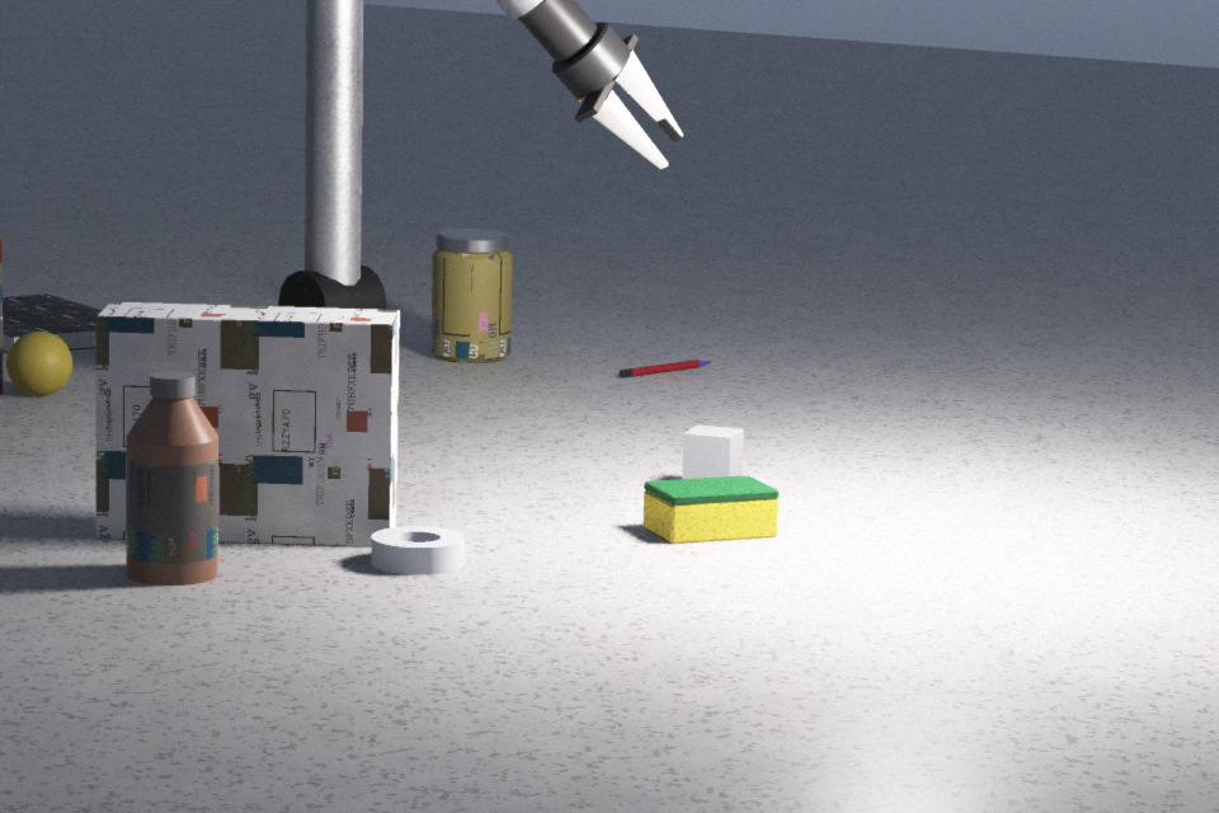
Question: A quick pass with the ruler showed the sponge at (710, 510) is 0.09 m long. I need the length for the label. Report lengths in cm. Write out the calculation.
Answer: Physical size ≈ 9.0 cm, as given
Answer: 9.0 cm
